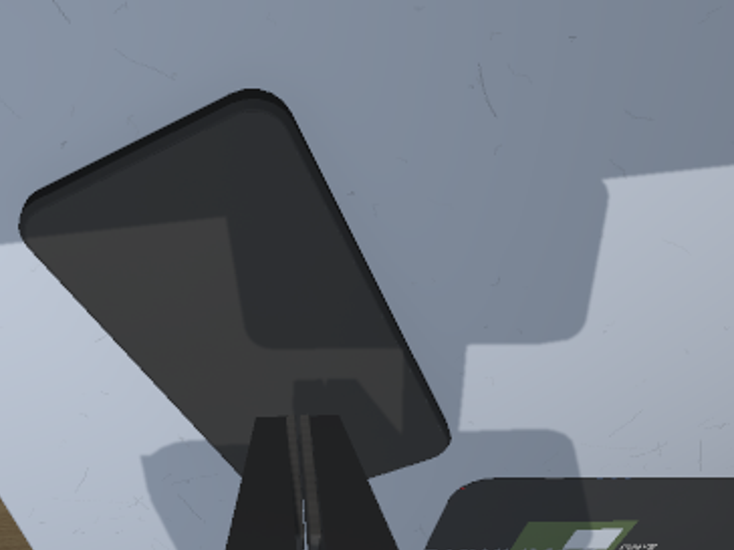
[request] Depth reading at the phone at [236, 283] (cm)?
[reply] 18 cm
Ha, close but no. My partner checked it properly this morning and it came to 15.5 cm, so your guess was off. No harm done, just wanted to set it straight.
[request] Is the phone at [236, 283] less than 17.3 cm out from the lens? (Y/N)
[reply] Y
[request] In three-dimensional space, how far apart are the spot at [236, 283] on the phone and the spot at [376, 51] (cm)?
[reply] 5.6 cm
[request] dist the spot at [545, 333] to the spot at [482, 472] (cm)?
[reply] 6.3 cm
